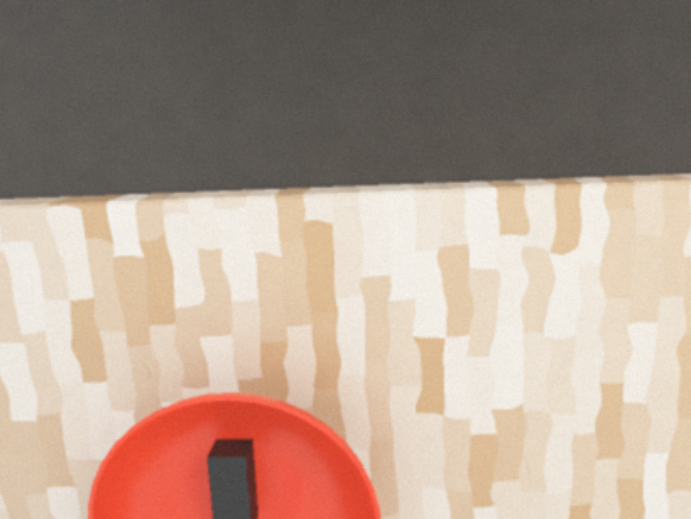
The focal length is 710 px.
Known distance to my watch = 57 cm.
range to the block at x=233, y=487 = 46 cm
